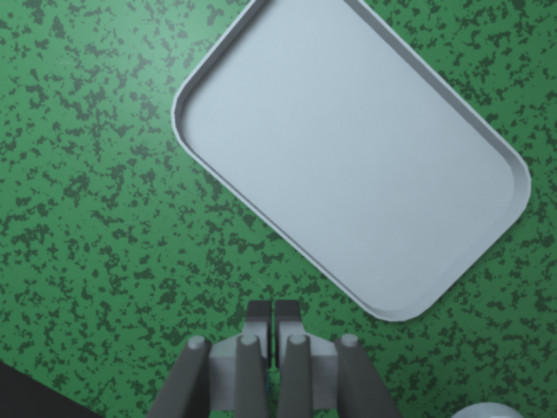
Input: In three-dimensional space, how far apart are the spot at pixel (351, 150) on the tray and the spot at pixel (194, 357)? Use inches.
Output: 9
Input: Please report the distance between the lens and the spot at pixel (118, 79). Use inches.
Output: 11
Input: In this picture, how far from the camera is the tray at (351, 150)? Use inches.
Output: 11
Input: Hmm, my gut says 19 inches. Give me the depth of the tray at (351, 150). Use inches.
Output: 11
